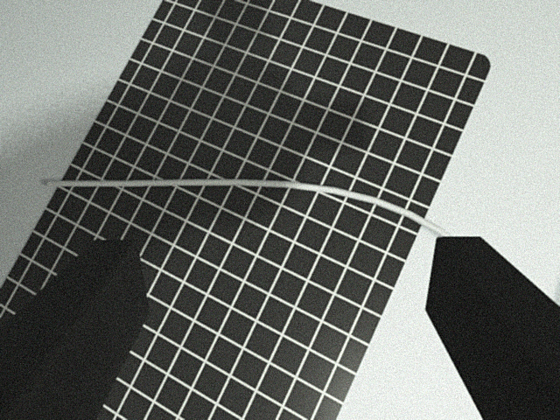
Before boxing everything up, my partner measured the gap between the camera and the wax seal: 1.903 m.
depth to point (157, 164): 0.343 m
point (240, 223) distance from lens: 0.32 m
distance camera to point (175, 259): 0.323 m
